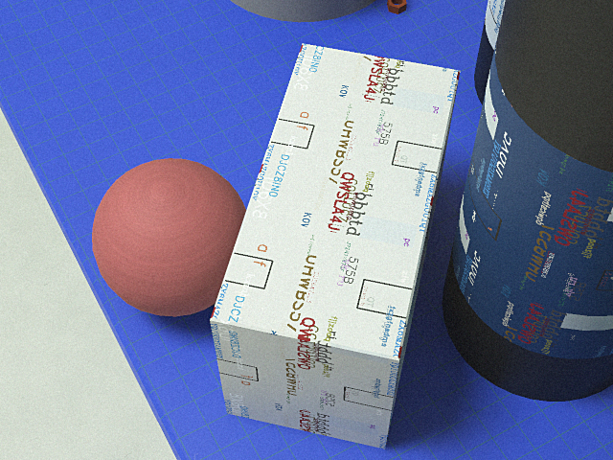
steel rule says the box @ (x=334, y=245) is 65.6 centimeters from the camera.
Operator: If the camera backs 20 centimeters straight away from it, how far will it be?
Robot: 85.6 centimeters
